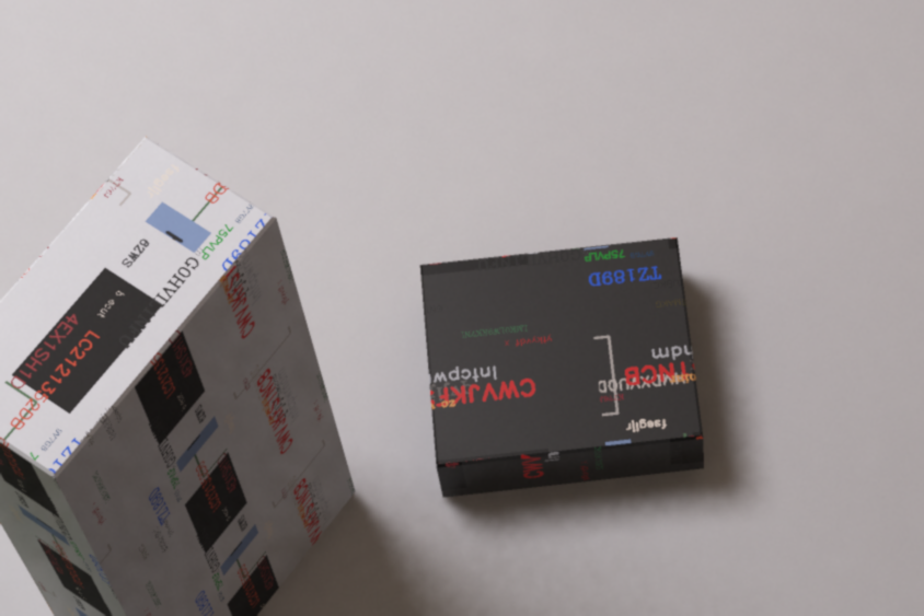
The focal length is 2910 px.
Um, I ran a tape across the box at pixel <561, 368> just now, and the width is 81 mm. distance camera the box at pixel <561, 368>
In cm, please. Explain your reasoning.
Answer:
True size = 8.1 cm (given)
Edges: (430, 381), (691, 352)
Size in the image = √((691 − 430)² + (381 − 352)²) = 263 px
Distance = focal length × true size / size in the image = 2910 × 8.1 / 263 = 89.6 cm
